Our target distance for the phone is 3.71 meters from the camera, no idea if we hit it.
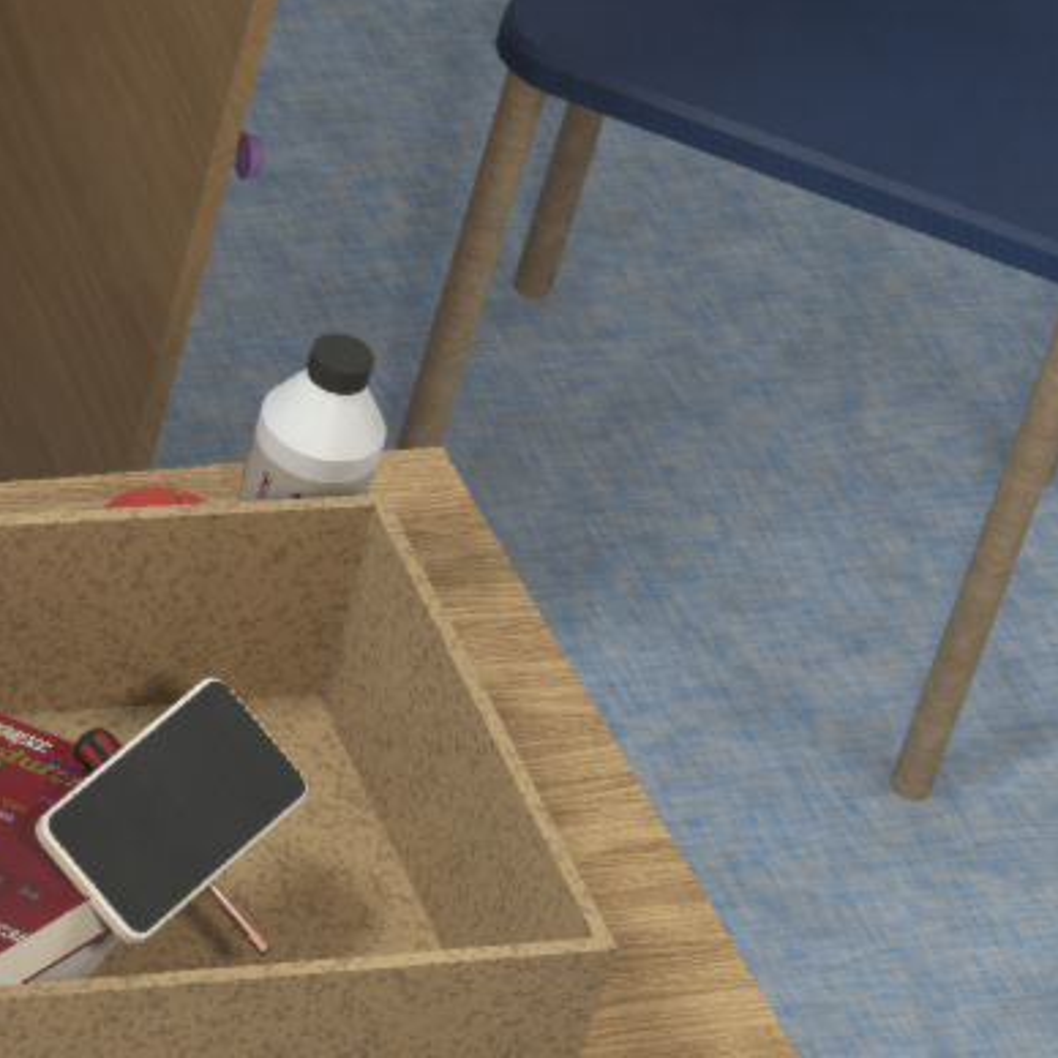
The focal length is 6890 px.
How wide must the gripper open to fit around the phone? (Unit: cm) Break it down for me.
Depth: about 300.5 cm
Edge pixels: (123, 751), (223, 870)
Size in the image = sqrt((223 - 123)^2 + (870 - 751)^2) = 155 px
Actual size = depth * size in the image / focal length = 300.5 * 155 / 6890 = 6.8 cm
